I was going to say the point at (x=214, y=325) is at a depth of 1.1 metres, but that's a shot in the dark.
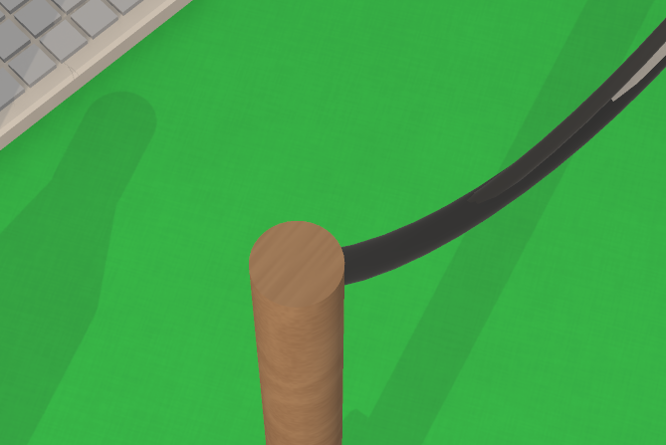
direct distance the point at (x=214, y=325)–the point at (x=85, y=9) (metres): 0.168
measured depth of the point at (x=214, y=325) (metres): 0.786
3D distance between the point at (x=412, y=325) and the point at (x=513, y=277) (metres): 0.05
